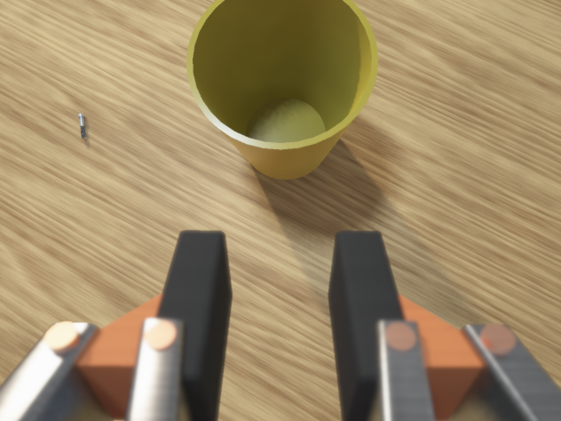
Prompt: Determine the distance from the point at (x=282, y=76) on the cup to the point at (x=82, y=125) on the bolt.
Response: I get 14.8 centimetres.

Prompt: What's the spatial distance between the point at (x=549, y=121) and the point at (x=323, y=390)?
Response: ~24 centimetres

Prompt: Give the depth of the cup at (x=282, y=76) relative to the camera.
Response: Around 25.7 centimetres.

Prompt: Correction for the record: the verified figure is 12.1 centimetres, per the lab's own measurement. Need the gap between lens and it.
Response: According to the information above, 12.1 centimetres.

